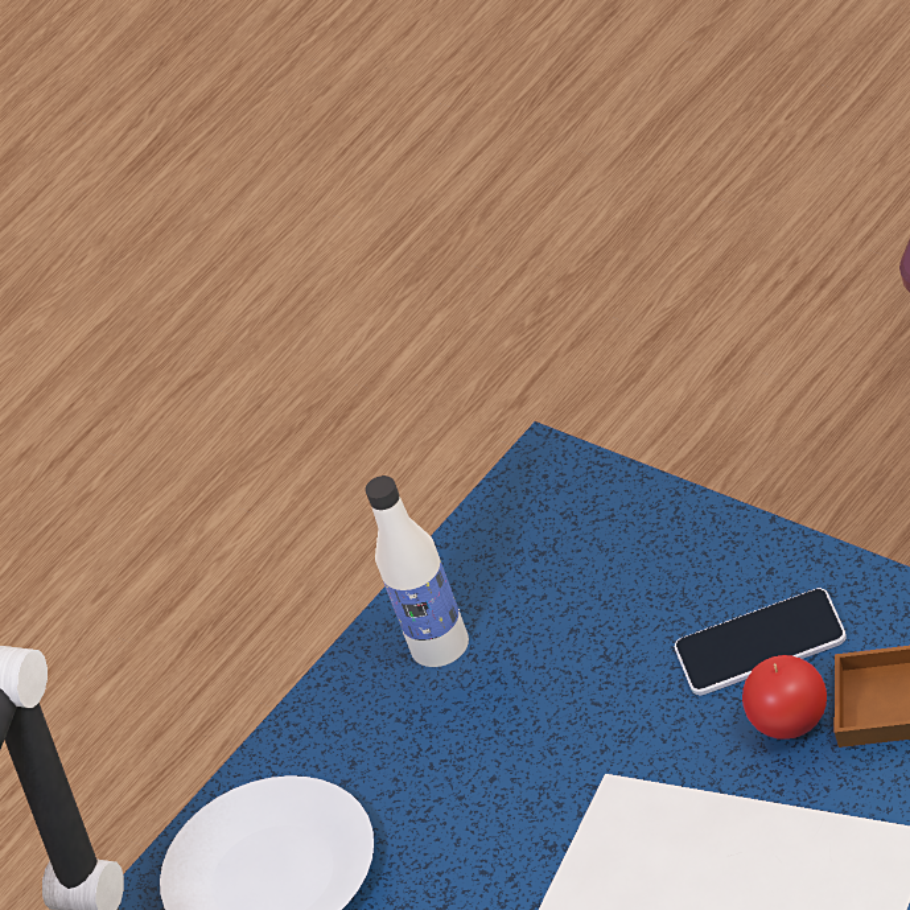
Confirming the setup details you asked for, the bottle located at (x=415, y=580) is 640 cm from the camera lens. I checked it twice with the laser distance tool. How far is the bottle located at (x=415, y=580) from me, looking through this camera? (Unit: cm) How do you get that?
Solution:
Depth = 640.0 cm (given)
There's nothing to calculate: the depth is 640.0 cm.
